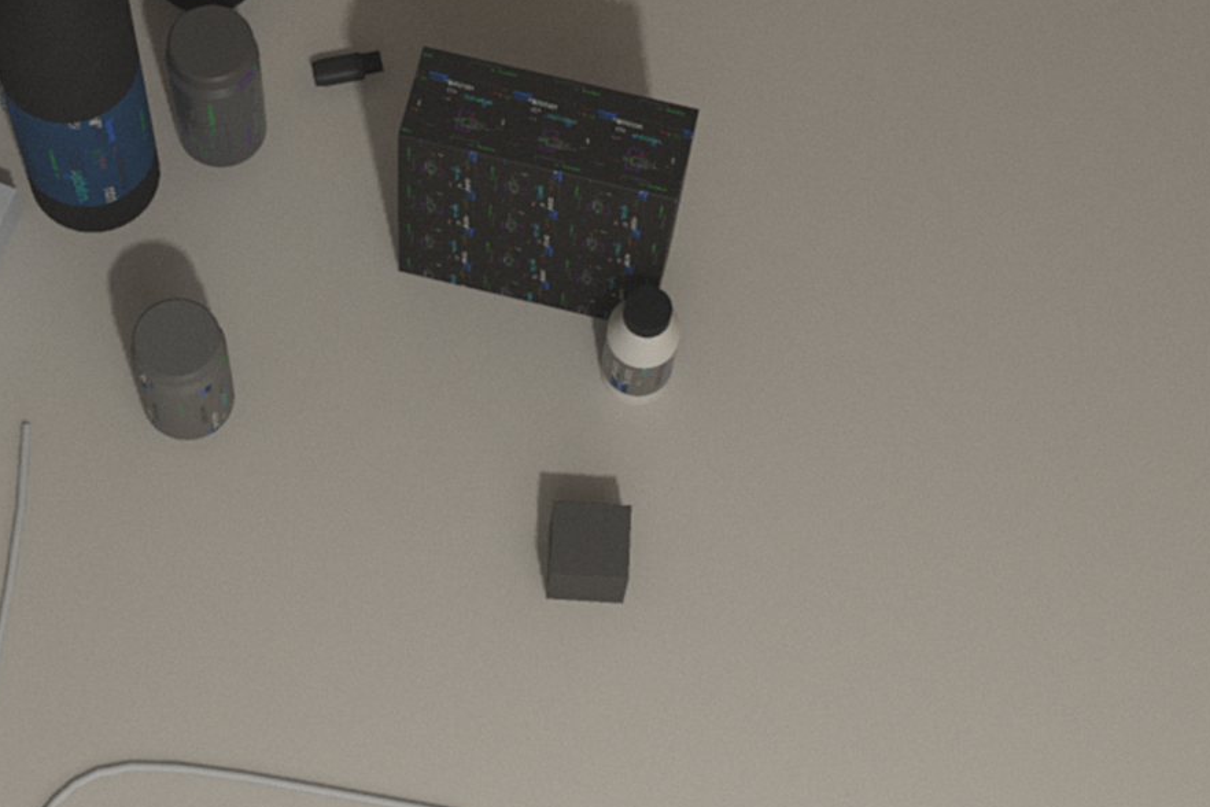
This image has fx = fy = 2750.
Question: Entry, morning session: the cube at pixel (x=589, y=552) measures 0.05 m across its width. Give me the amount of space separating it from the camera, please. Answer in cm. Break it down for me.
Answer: True span ≈ 5.0 cm (your figure)
Endpoints: (549, 549), (629, 554)
Span in the image = √((629 − 549)² + (554 − 549)²) = 80 px
Distance from the camera = focal length × true span / span in the image = 2750 × 5.0 / 80 = 171.9 cm
